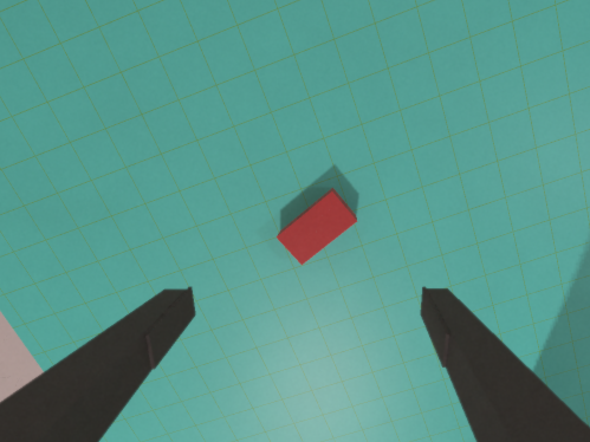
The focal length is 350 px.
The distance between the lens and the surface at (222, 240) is 26.5 cm.
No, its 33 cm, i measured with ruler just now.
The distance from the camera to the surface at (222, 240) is 33 cm.
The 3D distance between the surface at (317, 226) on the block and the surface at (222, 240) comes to 9.1 cm.
